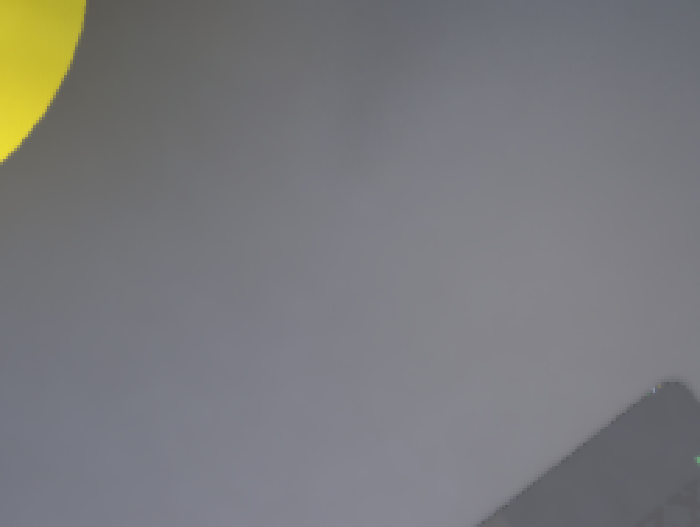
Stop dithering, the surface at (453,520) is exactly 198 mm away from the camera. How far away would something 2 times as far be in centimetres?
39.6
